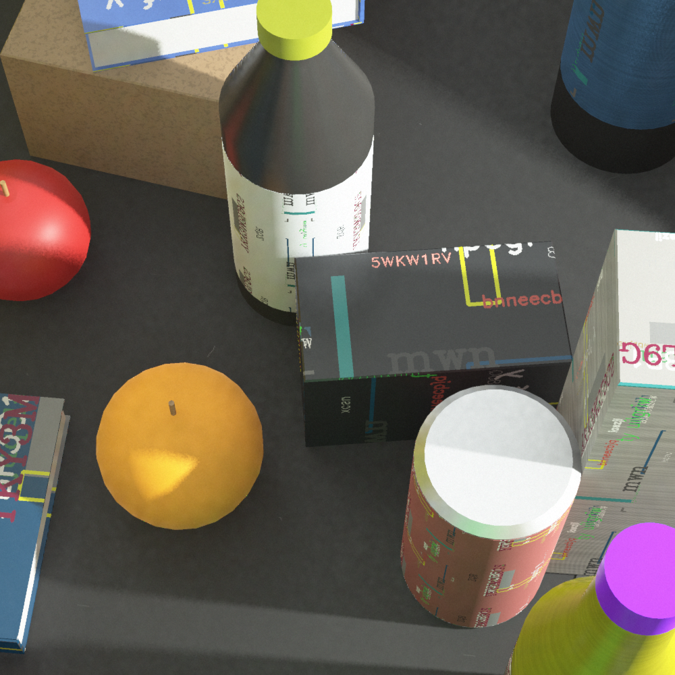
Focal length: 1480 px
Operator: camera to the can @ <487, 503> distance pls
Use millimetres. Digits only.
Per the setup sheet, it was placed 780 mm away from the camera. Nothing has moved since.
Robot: 780
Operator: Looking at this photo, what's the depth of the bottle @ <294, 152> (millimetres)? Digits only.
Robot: 844
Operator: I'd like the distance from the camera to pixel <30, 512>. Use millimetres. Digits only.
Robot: 925
